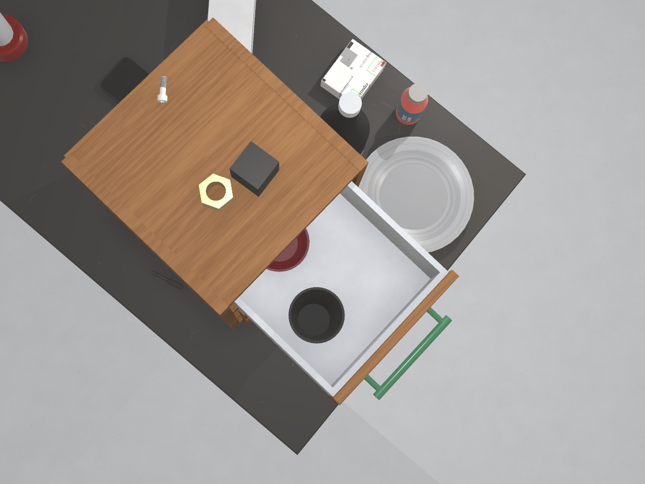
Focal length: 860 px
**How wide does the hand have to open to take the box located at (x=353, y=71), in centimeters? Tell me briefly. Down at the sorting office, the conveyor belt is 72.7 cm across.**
The physical width of the box located at (x=353, y=71) comes out to 7.2 cm.

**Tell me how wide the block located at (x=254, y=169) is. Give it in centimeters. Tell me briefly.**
Edge to edge, the block located at (x=254, y=169) spans 4.8 cm.

